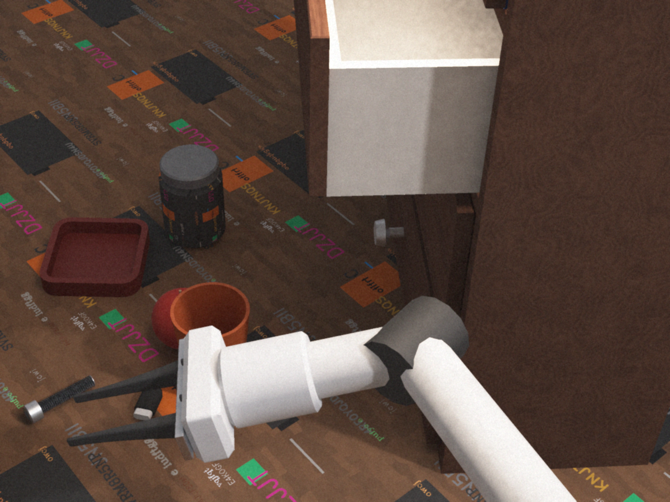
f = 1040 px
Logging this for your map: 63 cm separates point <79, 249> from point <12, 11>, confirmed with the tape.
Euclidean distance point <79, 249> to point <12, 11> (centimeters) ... 63
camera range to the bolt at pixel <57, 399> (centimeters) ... 112.5
